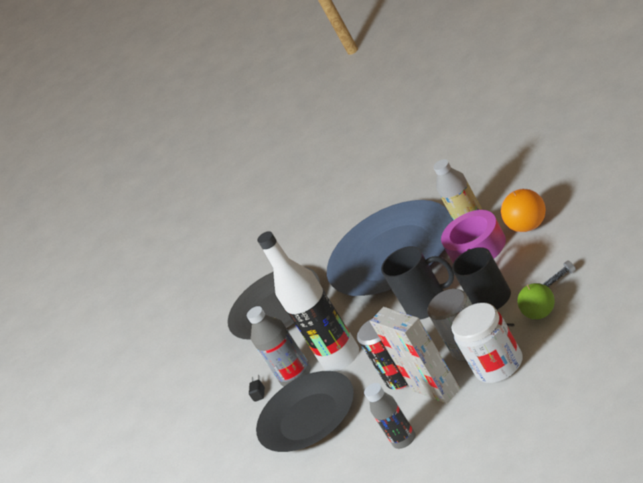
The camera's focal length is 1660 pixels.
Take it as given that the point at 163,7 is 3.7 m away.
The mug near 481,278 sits 2.3 m from the camera.
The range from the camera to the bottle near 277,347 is 2.38 m.
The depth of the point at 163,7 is 3.7 m.
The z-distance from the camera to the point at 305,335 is 2.37 m.
